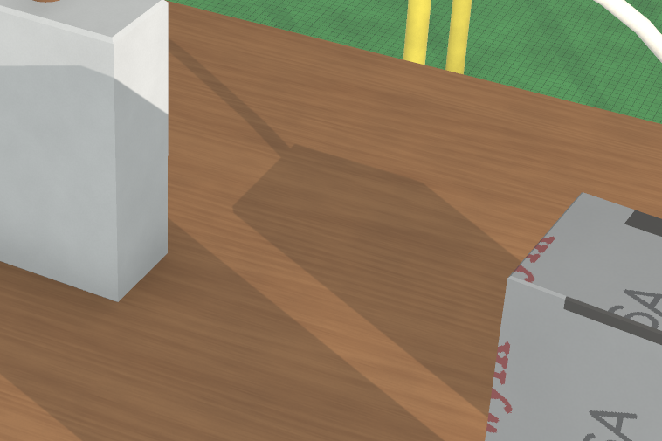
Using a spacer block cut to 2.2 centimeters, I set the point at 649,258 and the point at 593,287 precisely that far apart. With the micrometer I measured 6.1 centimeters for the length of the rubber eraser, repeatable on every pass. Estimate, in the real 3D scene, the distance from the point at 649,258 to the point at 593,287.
2.2 centimeters
